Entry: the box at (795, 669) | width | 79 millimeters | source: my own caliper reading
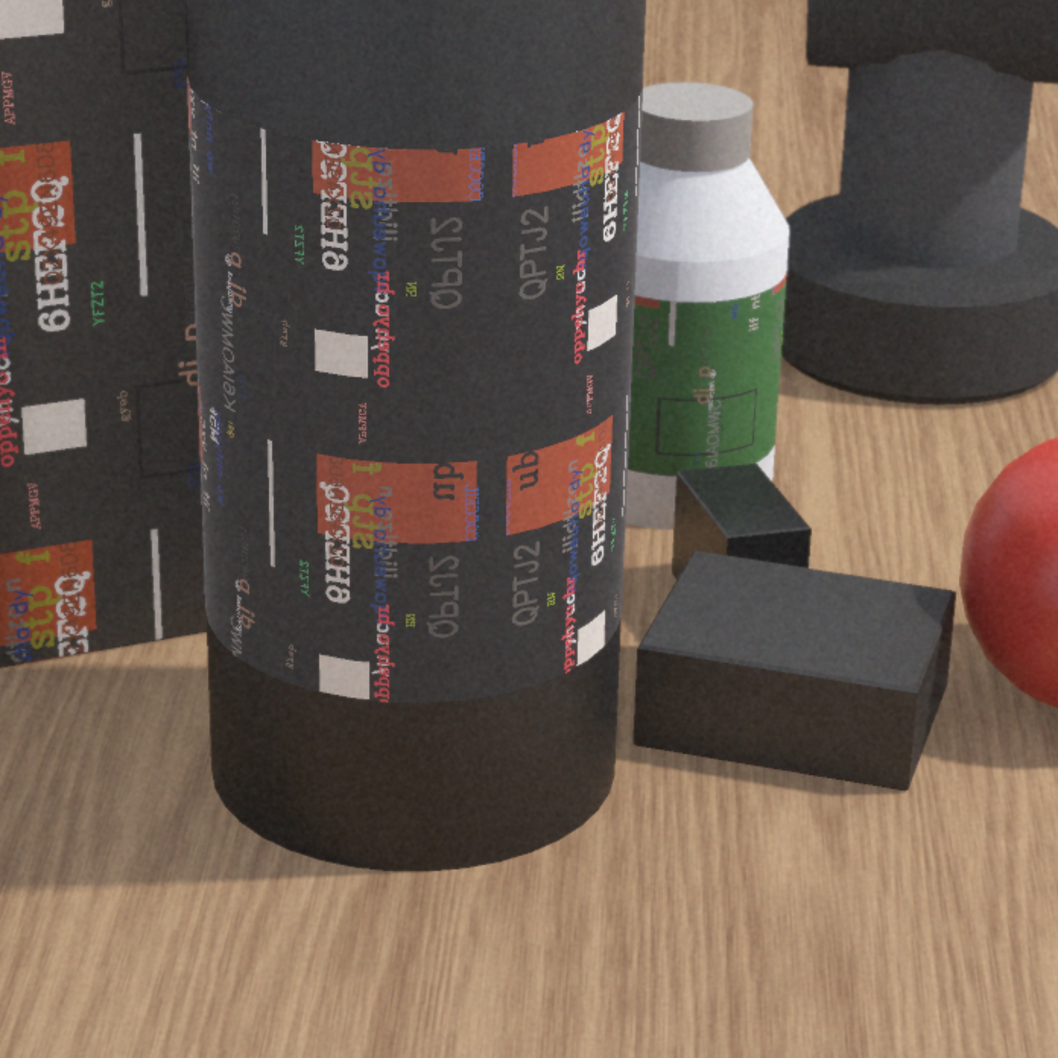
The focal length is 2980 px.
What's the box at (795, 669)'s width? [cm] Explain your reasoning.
Physical span = 7.9 cm (given)
Answer: 7.9 cm
